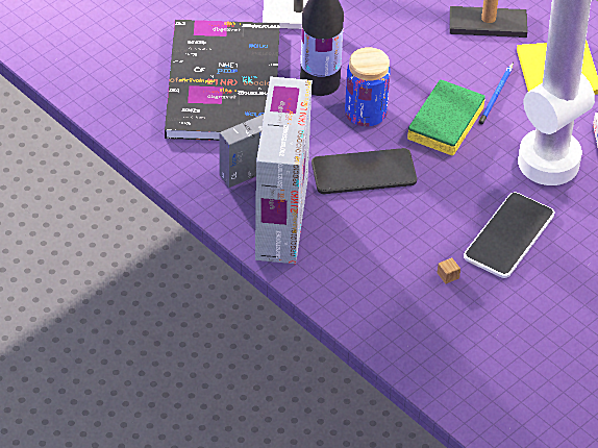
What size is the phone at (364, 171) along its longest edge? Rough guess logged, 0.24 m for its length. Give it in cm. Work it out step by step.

Depth ≈ 302.9 cm
Edge pixels: (314, 175), (412, 166)
Span in pixels = √((412 - 314)² + (175 - 166)²) = 98 px
Focal length ≈ 2120 px
True span = depth × span in pixels / focal length = 302.9 × 98 / 2120 = 14.0 cm
